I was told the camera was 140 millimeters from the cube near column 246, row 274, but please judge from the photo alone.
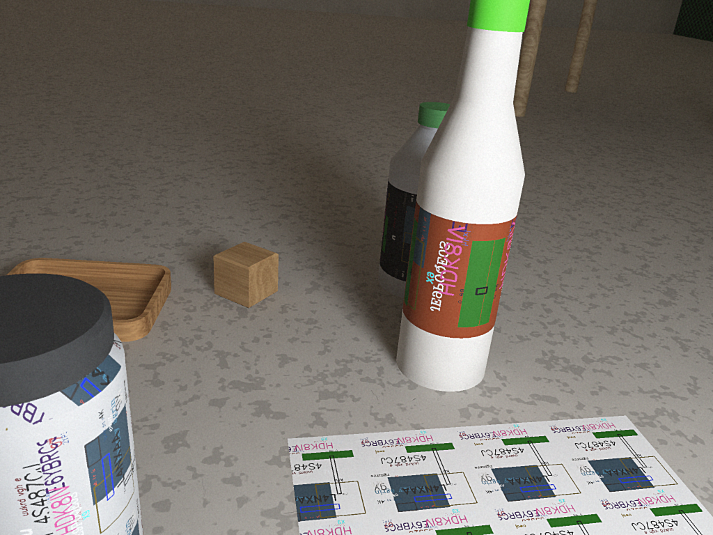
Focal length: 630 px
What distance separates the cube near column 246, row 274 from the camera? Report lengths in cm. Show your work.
True size ≈ 4.8 cm
Opposite edges: (214, 274), (277, 274)
Apparent size = 277 - 214 = 63 px
Depth = focal length · true size / apparent size = 630 · 4.8 / 63 = 48.0 cm
